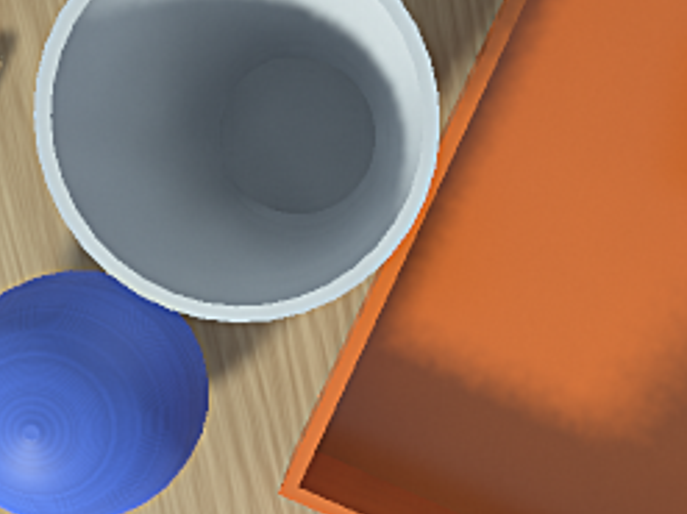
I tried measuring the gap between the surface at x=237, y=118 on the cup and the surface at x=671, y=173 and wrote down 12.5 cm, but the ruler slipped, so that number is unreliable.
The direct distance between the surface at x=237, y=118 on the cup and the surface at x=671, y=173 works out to 12.8 cm.
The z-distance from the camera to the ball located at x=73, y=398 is 21.8 cm.
